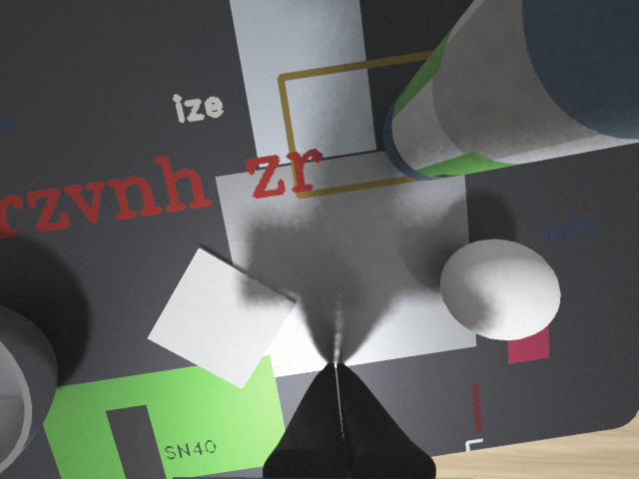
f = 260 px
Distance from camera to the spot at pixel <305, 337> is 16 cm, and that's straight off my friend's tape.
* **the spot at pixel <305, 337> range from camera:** 16 cm
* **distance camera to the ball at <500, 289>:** 11 cm
